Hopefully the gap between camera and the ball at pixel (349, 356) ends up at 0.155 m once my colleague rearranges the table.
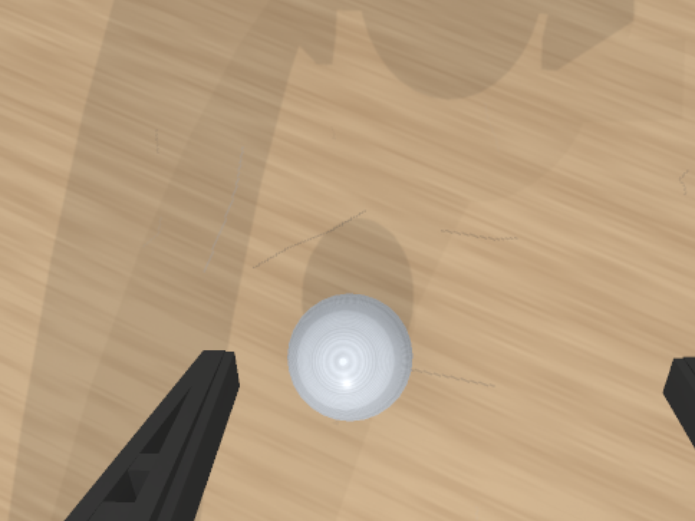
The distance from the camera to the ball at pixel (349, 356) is 0.157 m.
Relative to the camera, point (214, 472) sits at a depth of 0.197 m.
